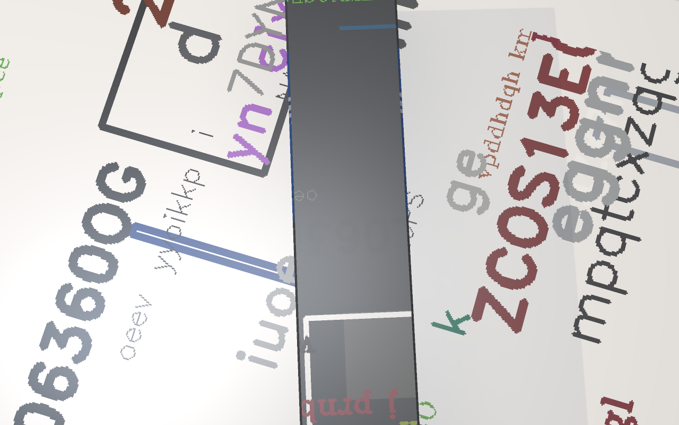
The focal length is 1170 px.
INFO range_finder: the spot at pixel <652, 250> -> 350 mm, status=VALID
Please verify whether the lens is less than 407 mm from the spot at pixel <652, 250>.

yes

